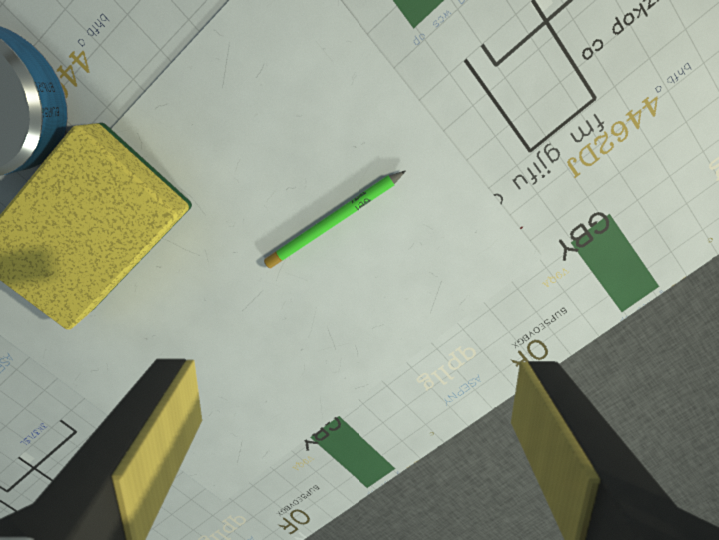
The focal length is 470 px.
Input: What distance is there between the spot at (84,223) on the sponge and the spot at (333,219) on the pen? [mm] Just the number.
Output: 151
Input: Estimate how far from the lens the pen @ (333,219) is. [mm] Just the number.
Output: 313
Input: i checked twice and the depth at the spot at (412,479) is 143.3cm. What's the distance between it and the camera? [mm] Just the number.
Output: 1433
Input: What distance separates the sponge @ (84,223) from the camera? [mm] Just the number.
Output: 267
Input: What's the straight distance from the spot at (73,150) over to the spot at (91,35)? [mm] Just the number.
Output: 67
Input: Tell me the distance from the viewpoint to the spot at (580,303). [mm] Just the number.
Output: 330
